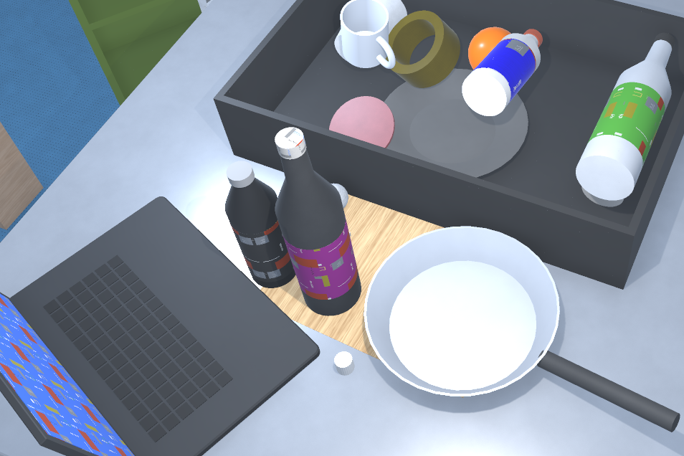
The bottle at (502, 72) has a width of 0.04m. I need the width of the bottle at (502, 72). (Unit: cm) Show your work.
True size ~ 4.0 cm (from the question)
There's nothing to calculate: the width is 4.0 cm.
